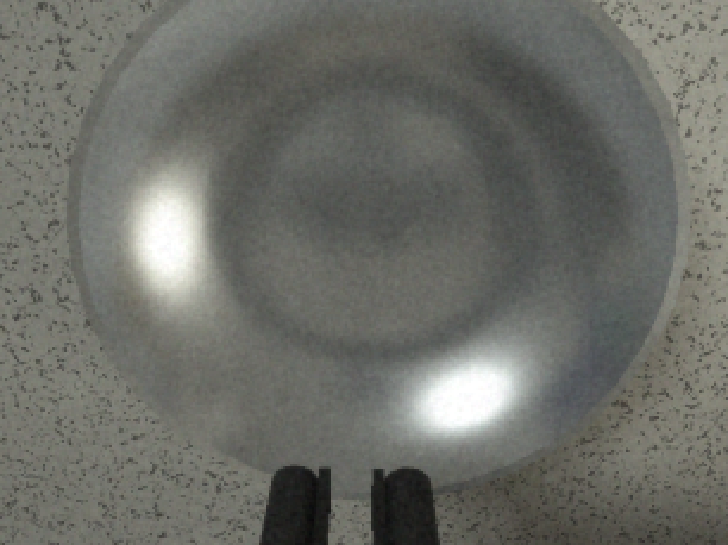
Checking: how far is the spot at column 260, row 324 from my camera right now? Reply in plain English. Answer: About 18.5 cm from the camera.
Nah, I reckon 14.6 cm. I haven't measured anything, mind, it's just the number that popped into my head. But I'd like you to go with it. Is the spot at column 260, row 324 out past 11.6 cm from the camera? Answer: Yes.
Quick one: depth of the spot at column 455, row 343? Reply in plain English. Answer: Roughly 18.8 cm.
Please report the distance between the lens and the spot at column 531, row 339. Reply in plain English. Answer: Around 17.9 cm.
